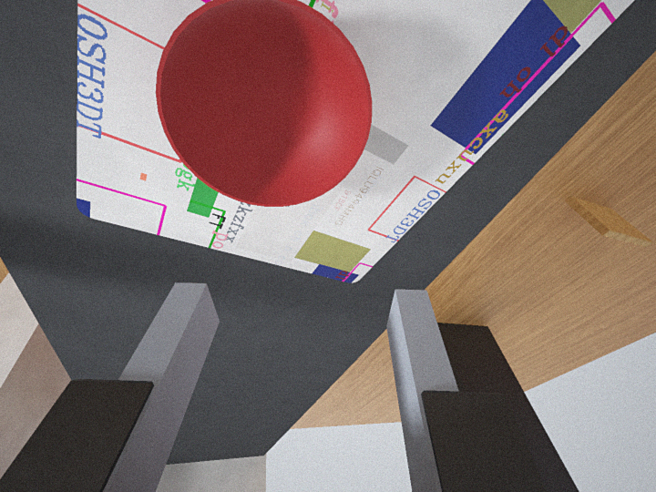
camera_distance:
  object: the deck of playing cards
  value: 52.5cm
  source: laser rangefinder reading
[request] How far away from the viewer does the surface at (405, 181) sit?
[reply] The surface at (405, 181) sits about 36.3cm away.
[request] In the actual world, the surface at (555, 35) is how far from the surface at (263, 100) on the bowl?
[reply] 27cm
